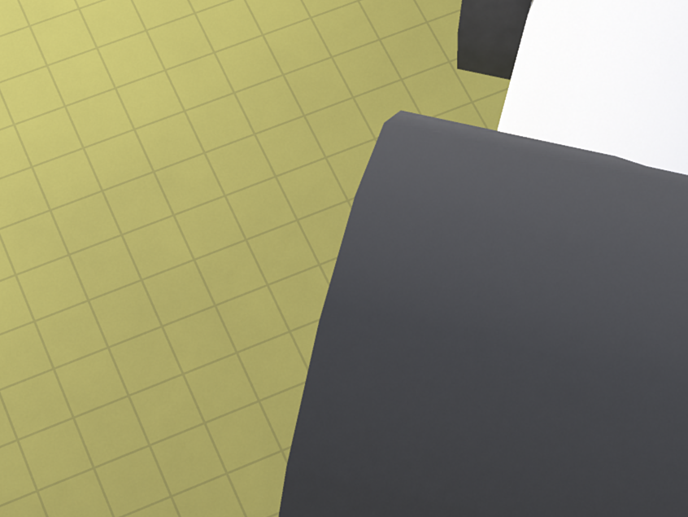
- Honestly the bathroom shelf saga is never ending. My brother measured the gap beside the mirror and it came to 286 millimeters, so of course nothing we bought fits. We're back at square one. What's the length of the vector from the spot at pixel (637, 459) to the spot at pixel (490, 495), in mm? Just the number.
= 24
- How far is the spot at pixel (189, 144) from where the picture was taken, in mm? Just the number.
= 662
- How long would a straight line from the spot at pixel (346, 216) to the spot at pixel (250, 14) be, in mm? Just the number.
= 95
